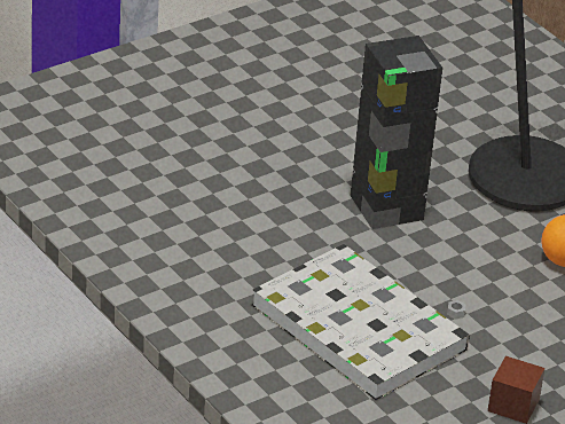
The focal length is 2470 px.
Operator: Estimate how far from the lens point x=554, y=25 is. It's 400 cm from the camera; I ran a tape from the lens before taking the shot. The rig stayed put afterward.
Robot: The stated value is 400 cm.
